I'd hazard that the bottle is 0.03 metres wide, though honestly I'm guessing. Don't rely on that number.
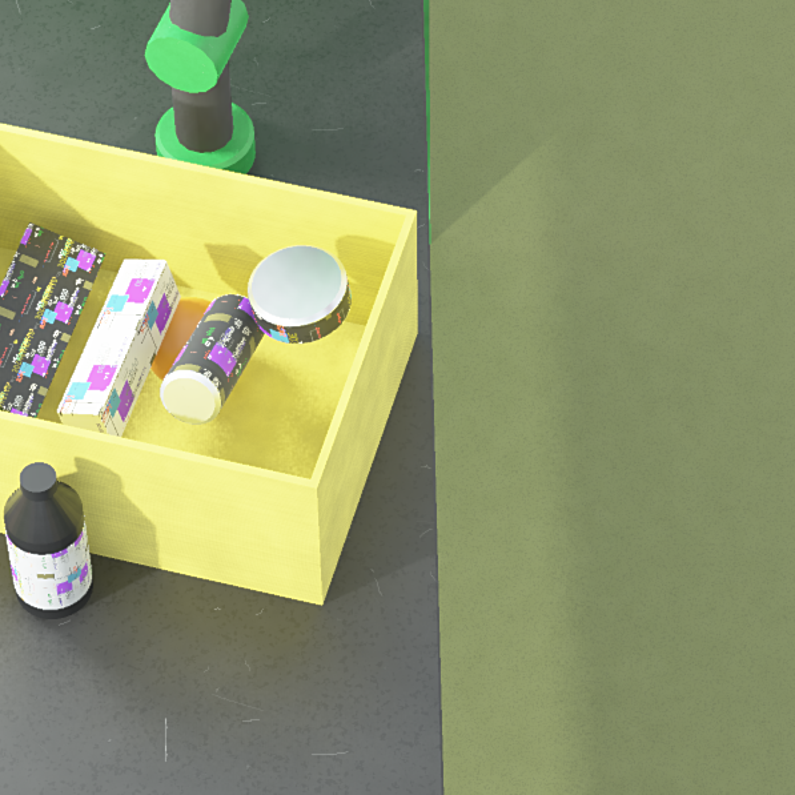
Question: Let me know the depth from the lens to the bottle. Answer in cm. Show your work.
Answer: Actual span ≈ 6.4 cm
Edge pixels: (8, 547), (85, 534)
Apparent span = √((85 − 8)² + (547 − 534)²) = 78 px
Focal length ≈ 3610 px
Distance = focal length × actual span / apparent span = 3610 × 6.4 / 78 = 296.2 cm
